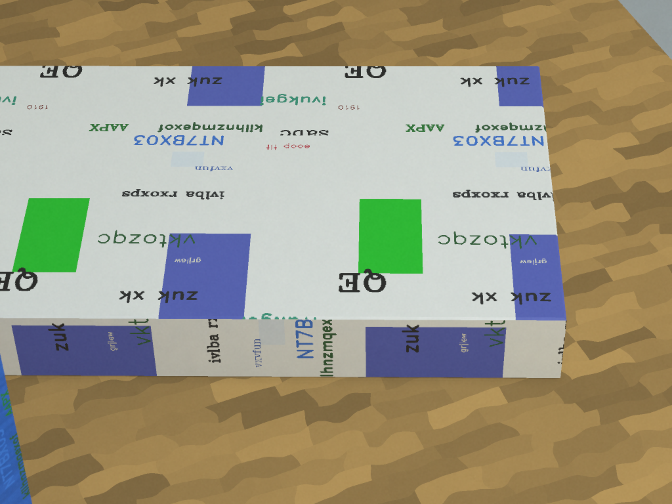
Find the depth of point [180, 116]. about 0.735 m
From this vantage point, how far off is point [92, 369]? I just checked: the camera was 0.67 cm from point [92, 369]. It looks closer to 0.668 m, so I'd double-check that 0.67 cm.
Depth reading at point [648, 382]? about 0.664 m
